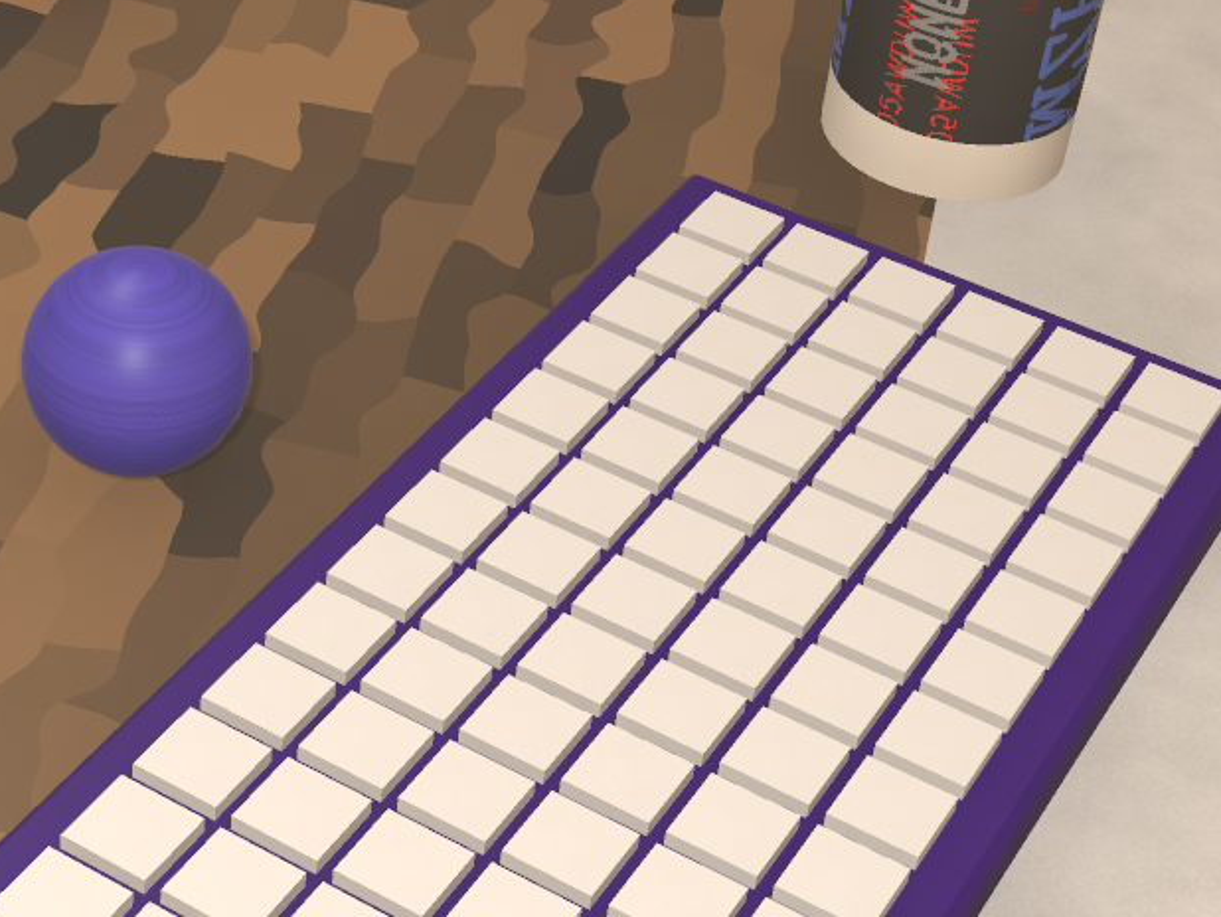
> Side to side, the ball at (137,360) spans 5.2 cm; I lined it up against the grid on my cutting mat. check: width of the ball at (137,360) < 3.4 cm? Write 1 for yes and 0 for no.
0
